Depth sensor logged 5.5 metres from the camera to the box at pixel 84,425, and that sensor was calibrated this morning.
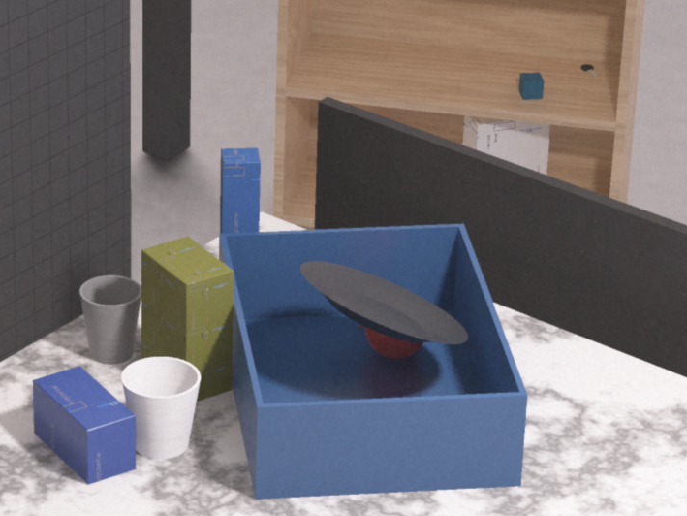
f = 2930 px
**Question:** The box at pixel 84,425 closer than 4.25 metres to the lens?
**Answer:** no

